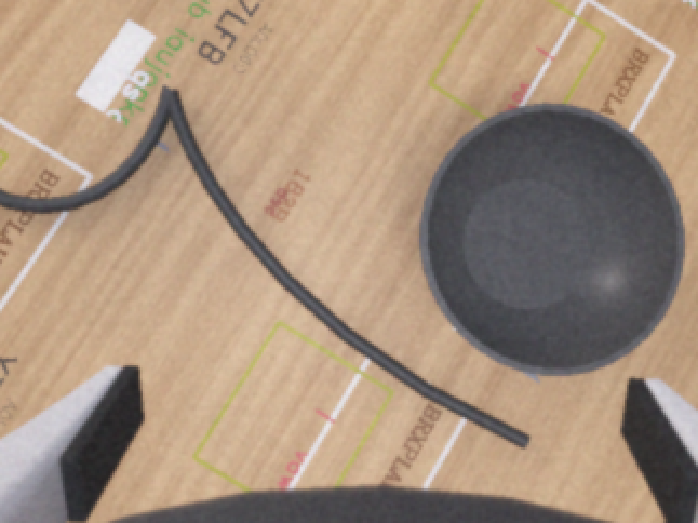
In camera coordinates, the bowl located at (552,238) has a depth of 30.9 centimeters.
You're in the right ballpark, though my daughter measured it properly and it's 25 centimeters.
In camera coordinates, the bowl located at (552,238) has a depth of 25 centimeters.
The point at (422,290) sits 25 centimeters from the camera.
